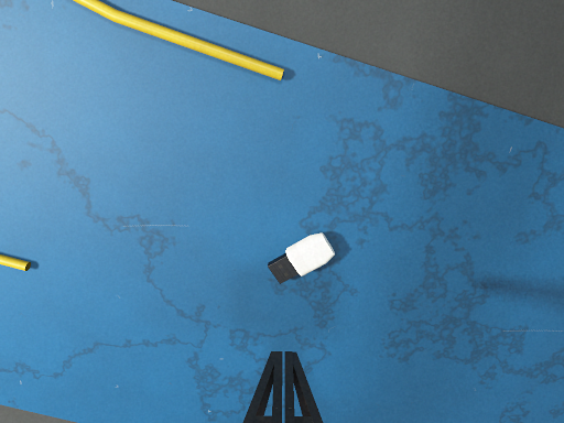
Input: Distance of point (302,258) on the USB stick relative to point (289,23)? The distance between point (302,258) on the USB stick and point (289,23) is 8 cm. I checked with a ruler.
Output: I get 8 cm.
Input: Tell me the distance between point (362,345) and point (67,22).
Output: 16.2 cm
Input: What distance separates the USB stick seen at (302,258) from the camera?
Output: That's 14.4 cm.
